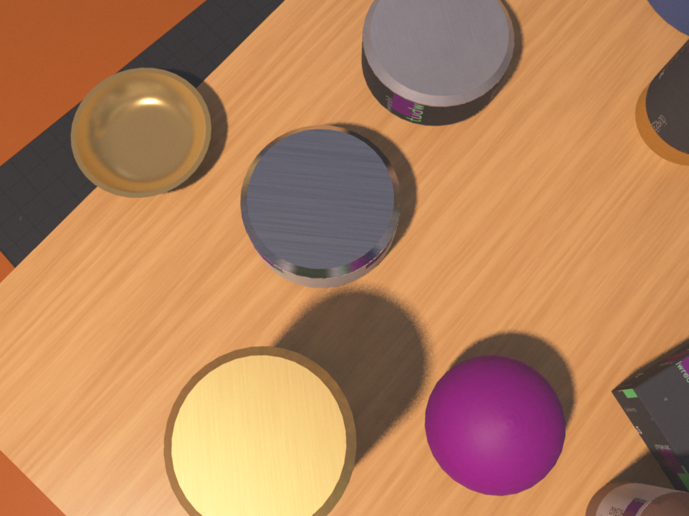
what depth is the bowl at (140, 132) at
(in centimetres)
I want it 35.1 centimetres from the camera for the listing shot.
40.9 centimetres.
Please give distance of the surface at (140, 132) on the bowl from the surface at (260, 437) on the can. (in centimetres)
21.8 centimetres.
